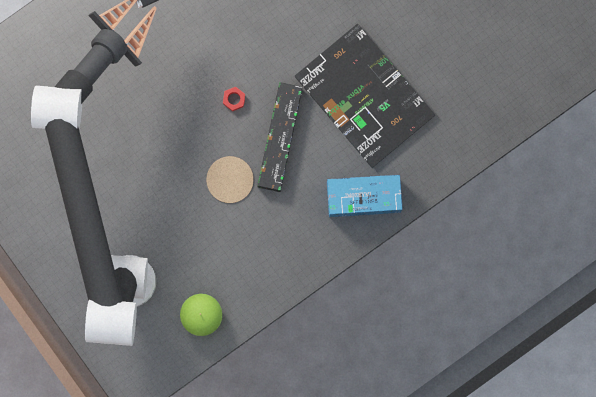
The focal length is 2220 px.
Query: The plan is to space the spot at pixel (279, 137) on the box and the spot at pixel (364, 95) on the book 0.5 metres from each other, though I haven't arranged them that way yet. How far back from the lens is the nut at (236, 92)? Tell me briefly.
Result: Looks like 4.12 metres.
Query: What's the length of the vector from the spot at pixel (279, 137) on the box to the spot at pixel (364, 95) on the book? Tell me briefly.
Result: About 0.18 metres apart.
